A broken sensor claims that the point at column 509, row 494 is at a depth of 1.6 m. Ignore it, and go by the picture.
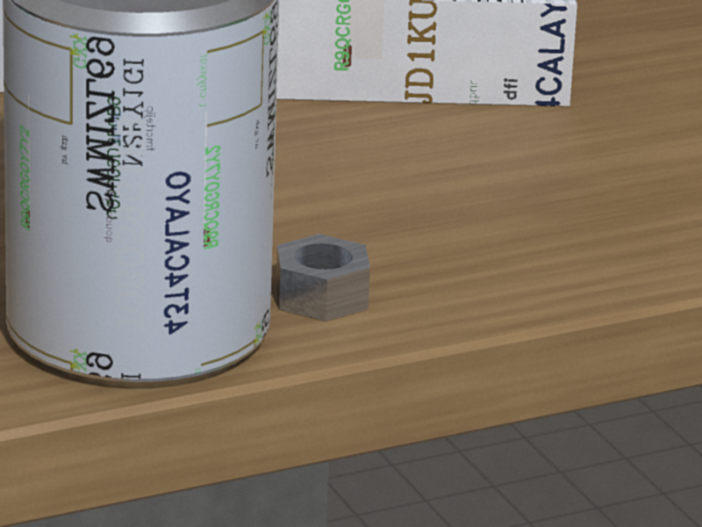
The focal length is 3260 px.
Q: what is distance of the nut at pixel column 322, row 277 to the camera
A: The z-distance from the camera to the nut at pixel column 322, row 277 is 0.924 m.
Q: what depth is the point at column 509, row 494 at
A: Along the camera's viewing axis, the point at column 509, row 494 is 2.477 m out.
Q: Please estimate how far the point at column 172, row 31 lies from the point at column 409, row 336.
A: The segment joining the point at column 172, row 31 and the point at column 409, row 336 has a length of 0.131 m.
